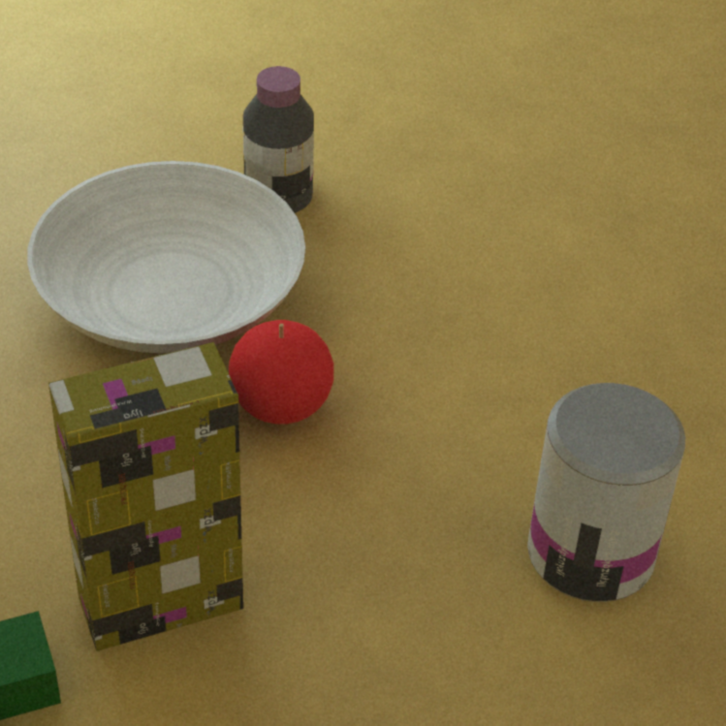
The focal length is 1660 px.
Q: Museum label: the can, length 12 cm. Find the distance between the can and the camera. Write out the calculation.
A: True size = 12.0 cm, as given
Endpoints: (575, 597), (628, 385)
Size in the image = √((628 - 575)² + (597 - 385)²) = 219 px
Depth = focal length · true size / size in the image = 1660 · 12.0 / 219 = 91.0 cm
